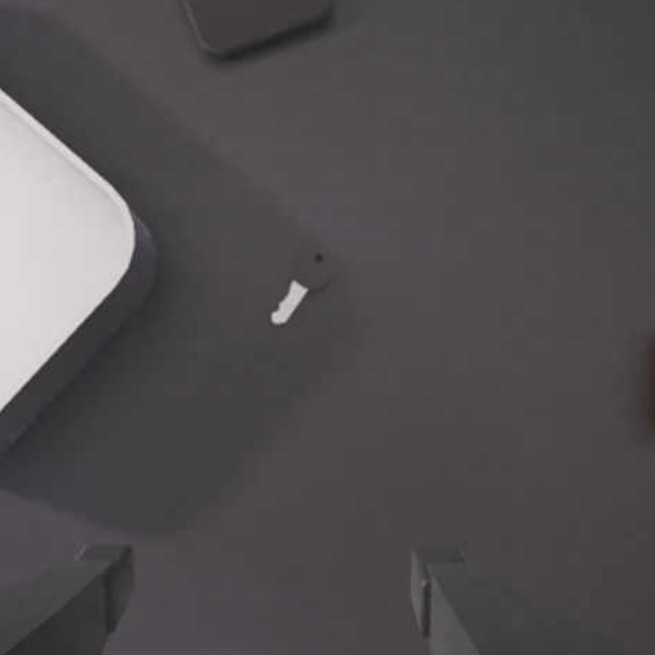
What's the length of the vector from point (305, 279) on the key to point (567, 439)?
That's roughly 0.146m.
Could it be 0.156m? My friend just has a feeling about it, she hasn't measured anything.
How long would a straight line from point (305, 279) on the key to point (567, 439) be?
Roughly 0.146m.
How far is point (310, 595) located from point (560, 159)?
Around 0.245m, point to point.
